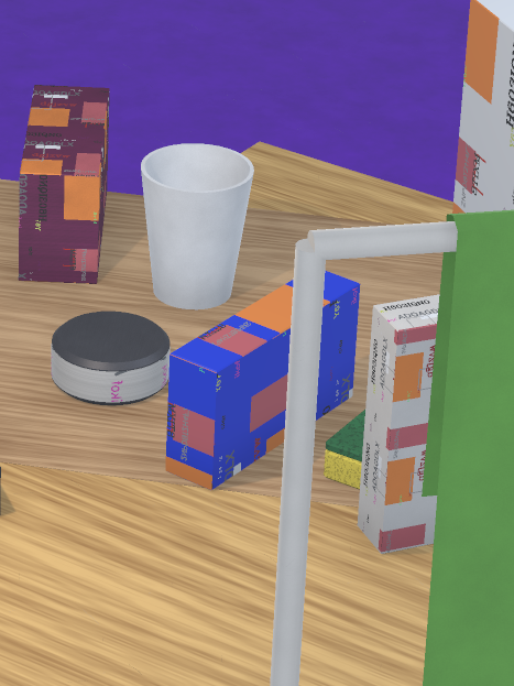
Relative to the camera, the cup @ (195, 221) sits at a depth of 227cm.
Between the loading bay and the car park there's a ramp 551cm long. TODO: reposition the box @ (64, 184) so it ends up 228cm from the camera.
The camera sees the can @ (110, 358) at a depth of 218cm.
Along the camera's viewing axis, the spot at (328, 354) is 216cm out.
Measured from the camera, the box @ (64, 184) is 231cm away.
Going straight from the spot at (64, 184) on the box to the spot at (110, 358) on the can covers 19cm.
